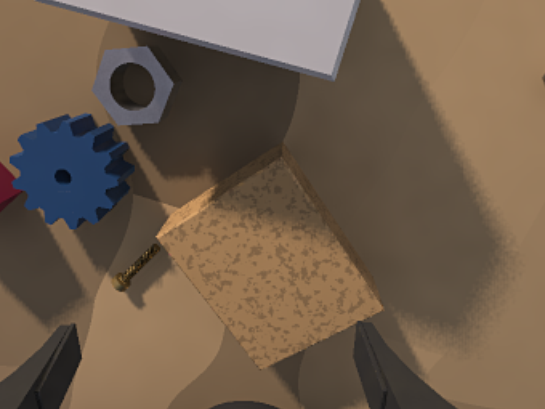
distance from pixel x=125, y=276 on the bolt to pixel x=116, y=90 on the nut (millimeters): 77
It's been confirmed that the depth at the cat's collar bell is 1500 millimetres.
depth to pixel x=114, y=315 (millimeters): 203
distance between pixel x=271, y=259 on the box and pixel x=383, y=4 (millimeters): 94
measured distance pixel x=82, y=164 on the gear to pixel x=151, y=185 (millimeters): 30
